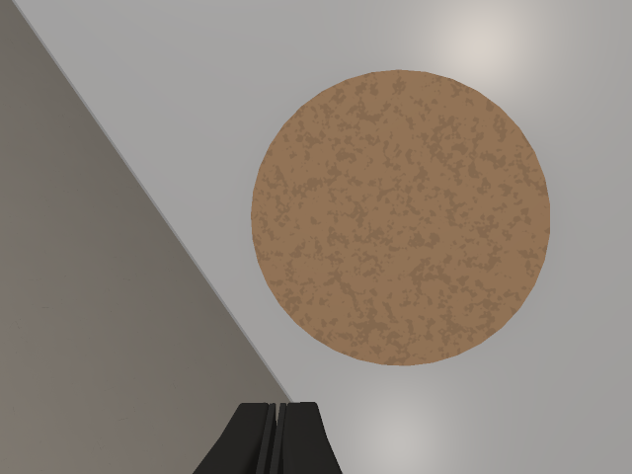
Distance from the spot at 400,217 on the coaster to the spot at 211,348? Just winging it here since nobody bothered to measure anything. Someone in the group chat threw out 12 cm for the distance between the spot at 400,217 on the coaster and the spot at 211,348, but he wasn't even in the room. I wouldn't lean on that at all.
50.7 cm.
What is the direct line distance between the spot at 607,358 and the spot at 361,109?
9.7 cm.
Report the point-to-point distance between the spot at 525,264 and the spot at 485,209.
1.8 cm.
